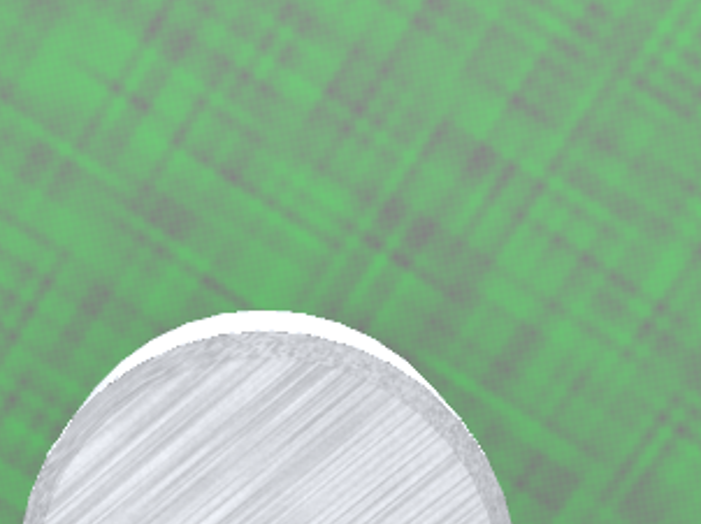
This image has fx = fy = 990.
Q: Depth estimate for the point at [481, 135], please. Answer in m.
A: Roughly 0.196 m.
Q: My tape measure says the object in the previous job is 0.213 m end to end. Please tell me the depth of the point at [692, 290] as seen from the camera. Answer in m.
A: Roughly 0.202 m.
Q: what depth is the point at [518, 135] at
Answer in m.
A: Roughly 0.196 m.
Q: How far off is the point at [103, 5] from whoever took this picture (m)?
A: Roughly 0.186 m.
